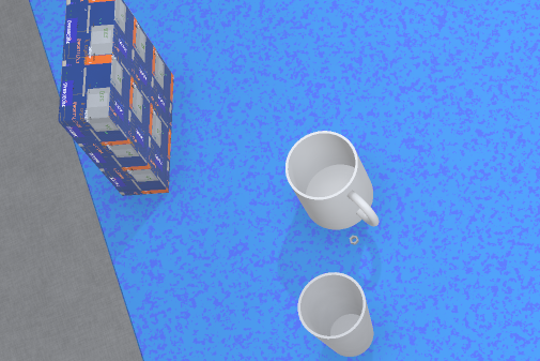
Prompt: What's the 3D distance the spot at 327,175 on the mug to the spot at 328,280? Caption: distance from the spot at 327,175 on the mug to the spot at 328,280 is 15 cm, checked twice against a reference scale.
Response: 15 cm

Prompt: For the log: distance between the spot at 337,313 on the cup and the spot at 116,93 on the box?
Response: 28 cm

